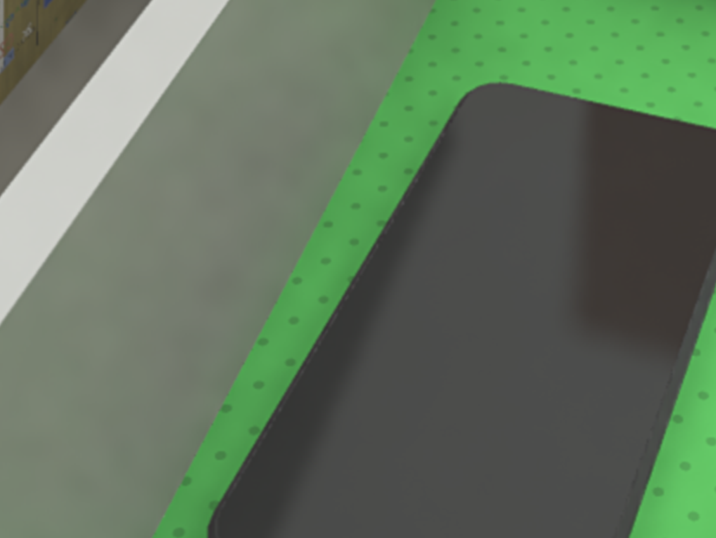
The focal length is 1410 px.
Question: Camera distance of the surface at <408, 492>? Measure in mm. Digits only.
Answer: 259

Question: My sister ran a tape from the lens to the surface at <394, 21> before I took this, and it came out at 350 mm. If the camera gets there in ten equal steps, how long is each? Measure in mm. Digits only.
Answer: 35

